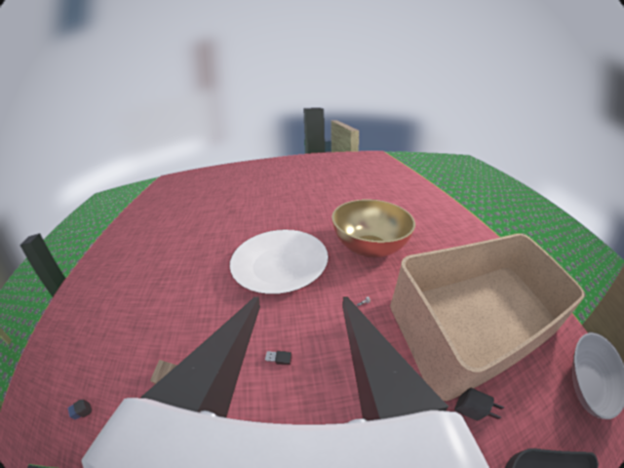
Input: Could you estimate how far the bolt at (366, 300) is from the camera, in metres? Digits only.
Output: 0.32
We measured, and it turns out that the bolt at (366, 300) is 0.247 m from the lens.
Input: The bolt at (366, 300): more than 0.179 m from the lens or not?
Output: Yes.
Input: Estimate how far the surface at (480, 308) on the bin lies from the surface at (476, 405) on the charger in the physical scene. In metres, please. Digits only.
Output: 0.13
